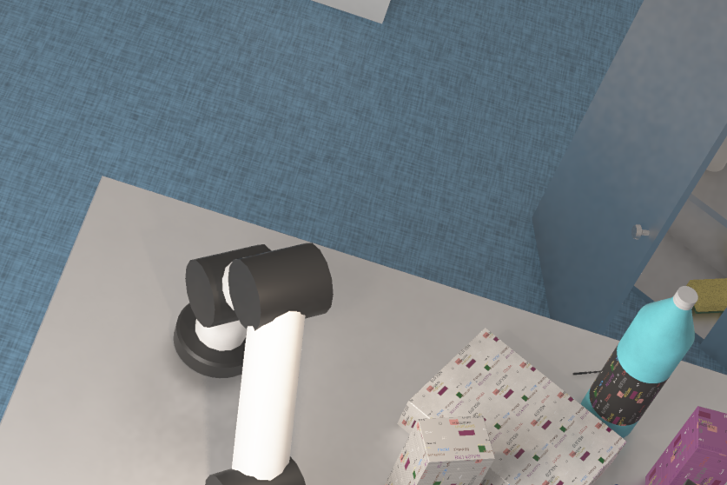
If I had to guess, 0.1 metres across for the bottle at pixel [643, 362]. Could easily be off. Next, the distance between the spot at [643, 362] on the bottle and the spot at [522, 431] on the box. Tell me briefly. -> Just about 0.2 metres.
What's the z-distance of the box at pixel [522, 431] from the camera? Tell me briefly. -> Approximately 2.37 metres.
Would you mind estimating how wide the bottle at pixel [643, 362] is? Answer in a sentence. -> I'd estimate 0.09 metres.
